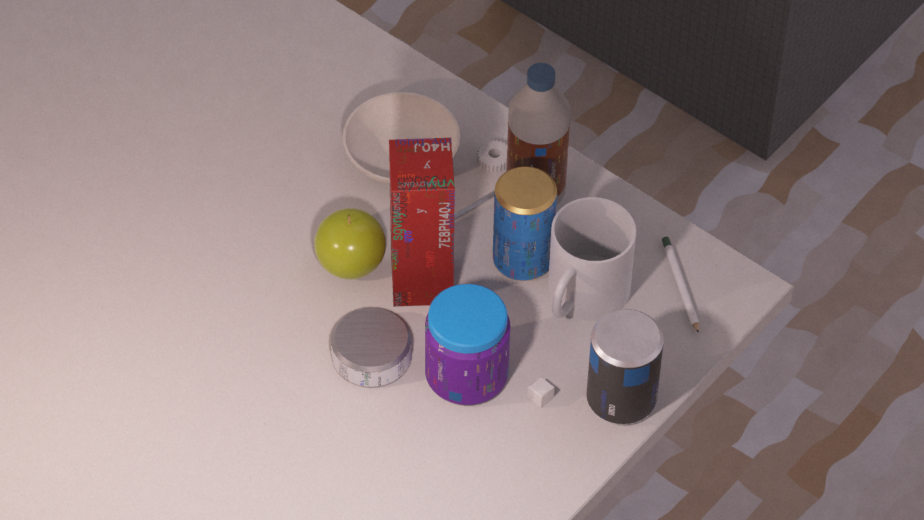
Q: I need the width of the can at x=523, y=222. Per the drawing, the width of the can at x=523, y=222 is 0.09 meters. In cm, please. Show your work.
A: True size ≈ 9.0 cm (as stated)
Answer: 9.0 cm
